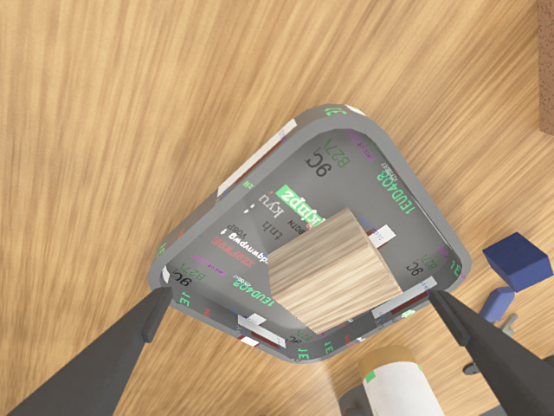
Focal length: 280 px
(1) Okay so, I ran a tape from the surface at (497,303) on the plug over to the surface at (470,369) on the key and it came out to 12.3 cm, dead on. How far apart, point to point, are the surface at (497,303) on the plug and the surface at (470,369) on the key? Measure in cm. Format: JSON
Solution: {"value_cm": 12.3}
